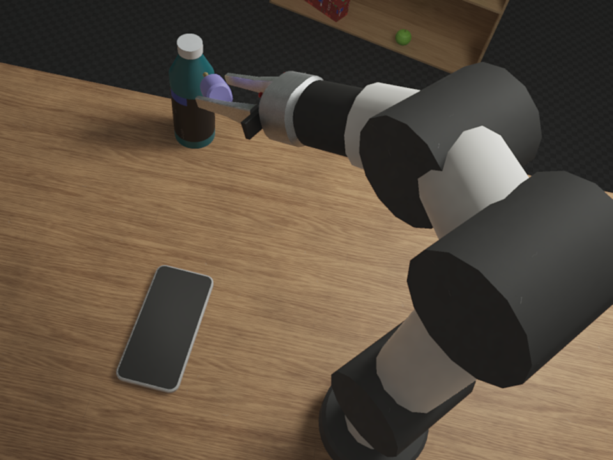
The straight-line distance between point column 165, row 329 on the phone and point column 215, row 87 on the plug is 30 centimetres.
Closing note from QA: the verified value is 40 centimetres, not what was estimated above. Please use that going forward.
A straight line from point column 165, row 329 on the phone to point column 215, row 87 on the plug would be 40 centimetres long.
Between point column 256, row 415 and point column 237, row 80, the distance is 48 centimetres.
